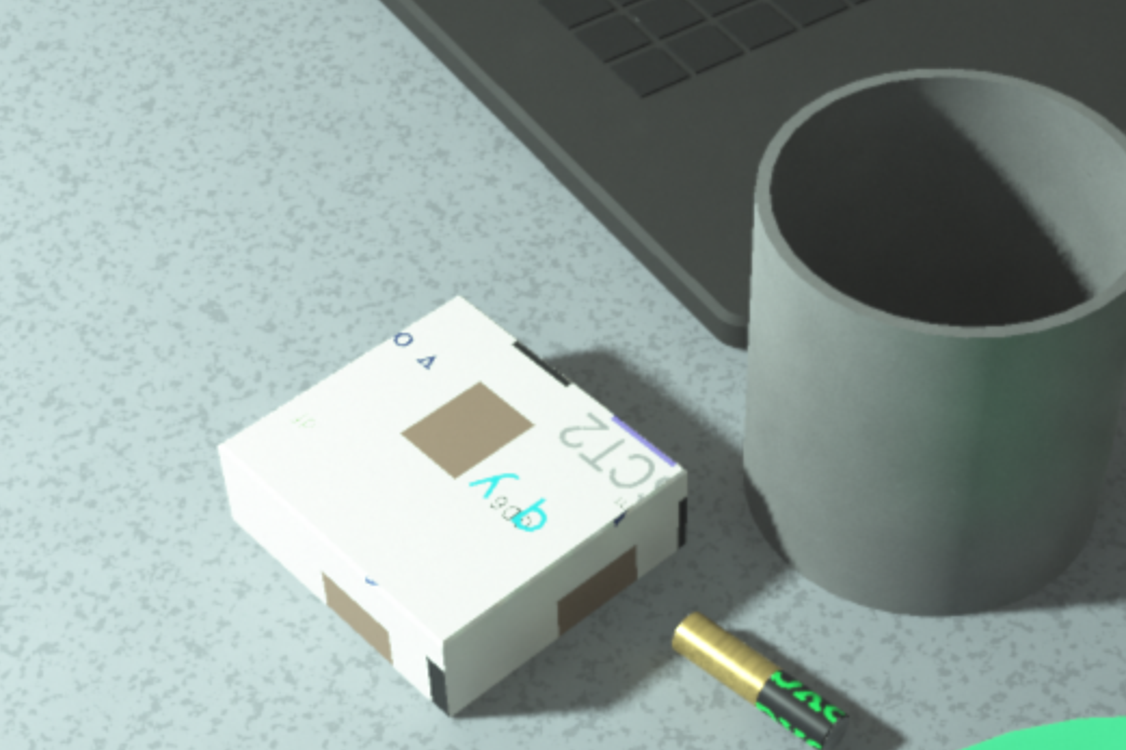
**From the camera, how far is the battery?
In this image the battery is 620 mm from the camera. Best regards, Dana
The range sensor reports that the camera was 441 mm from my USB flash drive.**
620 mm

